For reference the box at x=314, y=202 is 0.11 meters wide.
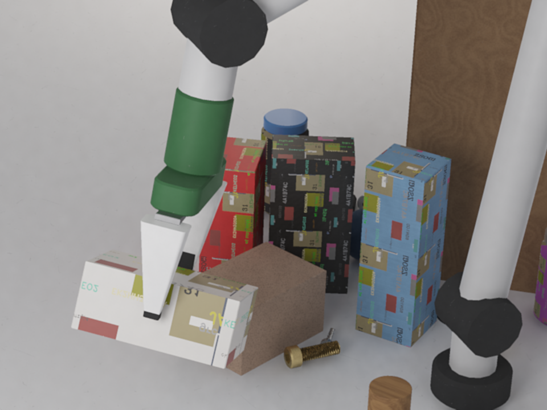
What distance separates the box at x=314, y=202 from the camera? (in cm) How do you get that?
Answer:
True span ≈ 11.0 cm (from the question)
Endpoints: (269, 212), (351, 215)
Span in pixels = sqrt((351 - 269)^2 + (215 - 212)^2) = 82 px
Focal length ≈ 1770 px
Distance = focal length * true span / span in pixels = 1770 * 11.0 / 82 = 237.4 cm
